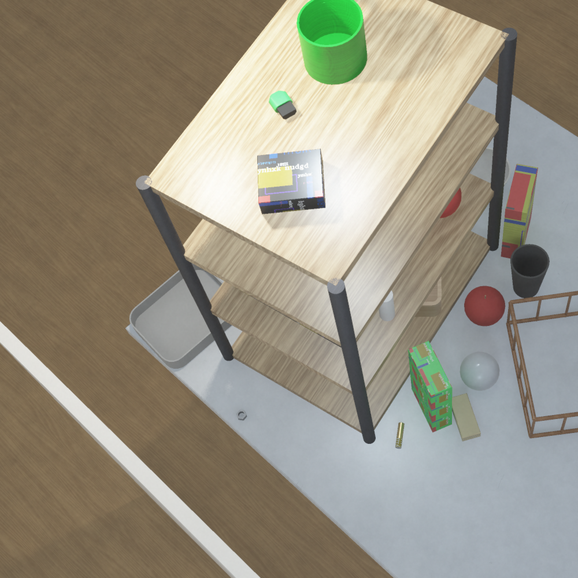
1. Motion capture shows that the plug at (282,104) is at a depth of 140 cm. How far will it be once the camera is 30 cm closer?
110 cm
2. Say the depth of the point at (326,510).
179 cm
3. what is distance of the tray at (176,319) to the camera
197 cm
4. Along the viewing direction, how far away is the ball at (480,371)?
179 cm
